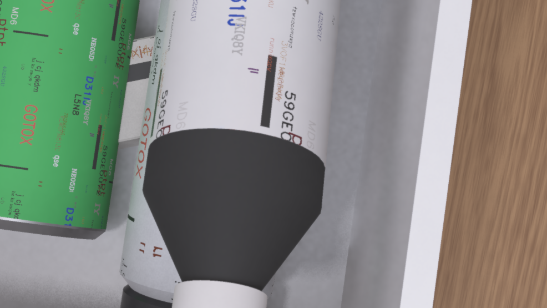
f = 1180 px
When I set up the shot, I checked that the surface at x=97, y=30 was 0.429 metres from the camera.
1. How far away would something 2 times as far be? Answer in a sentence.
That comes to 0.858 metres.
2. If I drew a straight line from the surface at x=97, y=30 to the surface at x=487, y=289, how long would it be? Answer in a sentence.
I get 0.19 metres.
